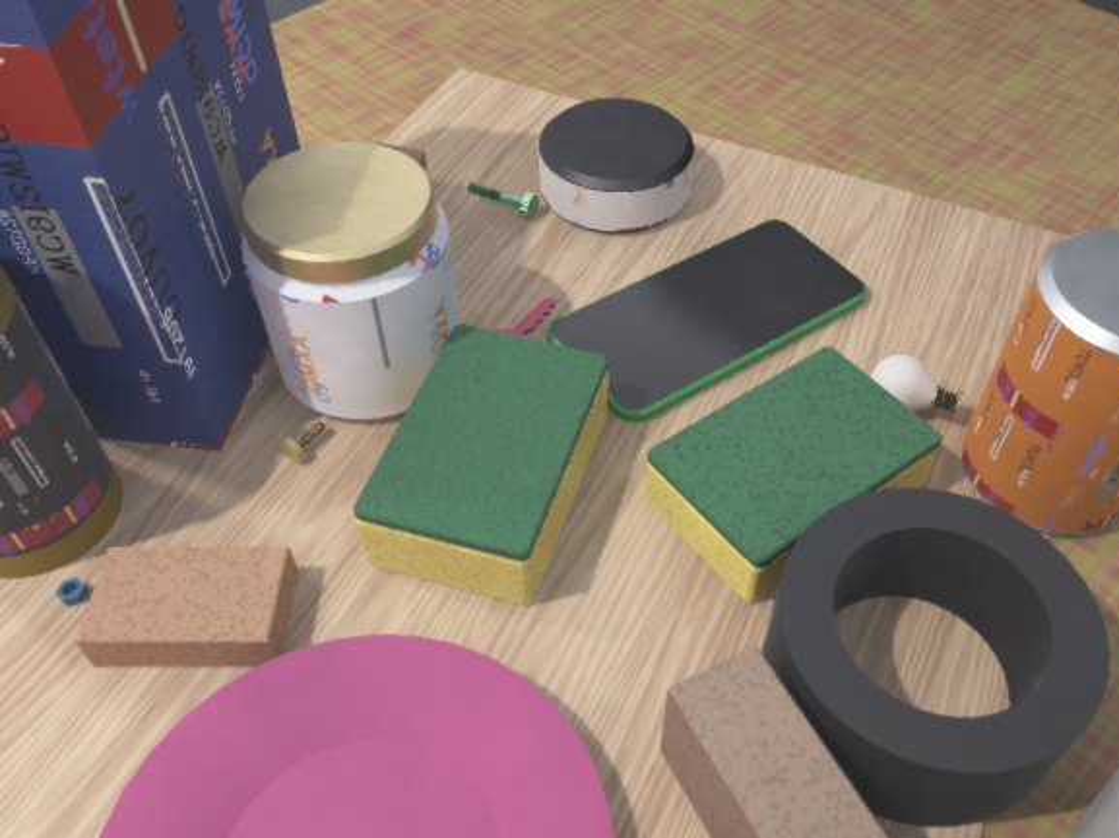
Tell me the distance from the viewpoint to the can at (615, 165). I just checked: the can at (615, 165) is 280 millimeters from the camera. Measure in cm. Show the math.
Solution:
Depth = 28.0 cm, as given
No estimate is needed, so the answer is 28.0 cm.
